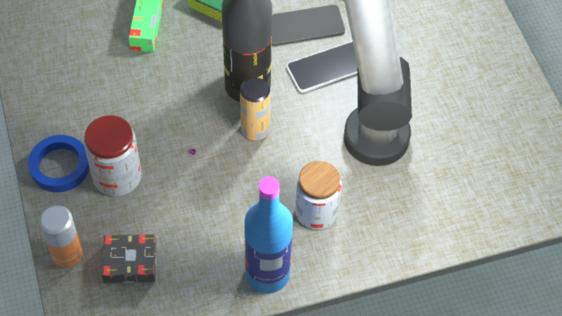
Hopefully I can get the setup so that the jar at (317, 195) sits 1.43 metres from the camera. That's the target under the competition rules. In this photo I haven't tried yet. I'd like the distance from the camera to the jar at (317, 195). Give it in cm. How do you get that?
Actual size ≈ 7.2 cm
Edges: (296, 193), (339, 196)
Apparent size = √((339 - 296)² + (196 - 193)²) = 43 px
Focal length ≈ 1090 px
Distance from the camera = focal length × actual size / apparent size = 1090 × 7.2 / 43 = 182.5 cm
